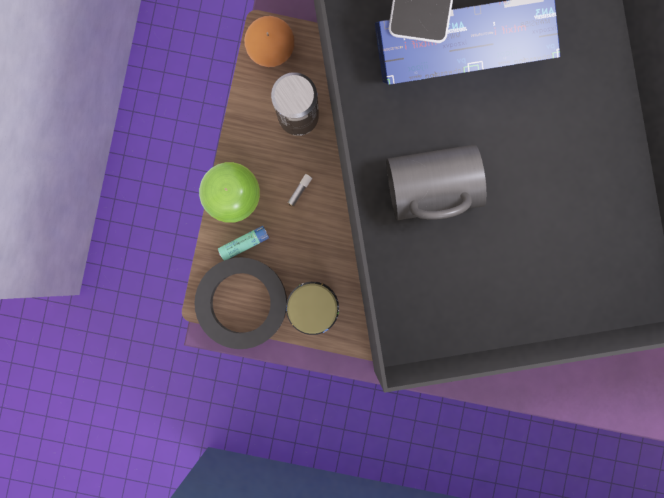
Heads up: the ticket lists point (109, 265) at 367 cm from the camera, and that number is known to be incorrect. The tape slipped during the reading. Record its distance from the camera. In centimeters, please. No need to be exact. 186 cm
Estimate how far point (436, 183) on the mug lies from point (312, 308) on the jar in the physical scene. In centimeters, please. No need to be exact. 21 cm
